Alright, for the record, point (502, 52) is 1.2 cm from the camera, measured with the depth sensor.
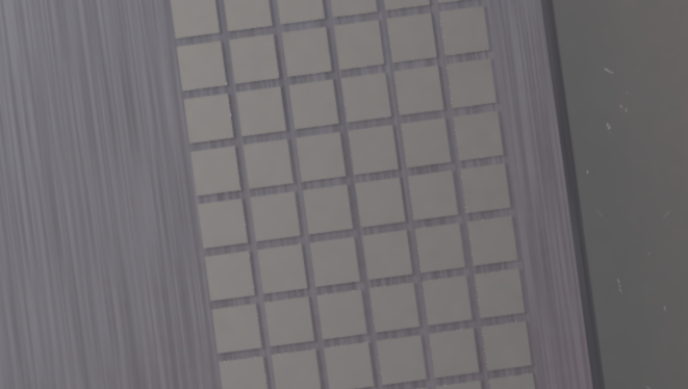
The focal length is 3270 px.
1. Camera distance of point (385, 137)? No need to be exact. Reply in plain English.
1.17m or so.
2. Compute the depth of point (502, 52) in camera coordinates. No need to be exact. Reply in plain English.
Roughly 1.17m. The 1.2 cm figure must have the wrong number or unit.
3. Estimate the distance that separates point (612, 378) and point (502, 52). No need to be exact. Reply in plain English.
My estimate is 0.12m.
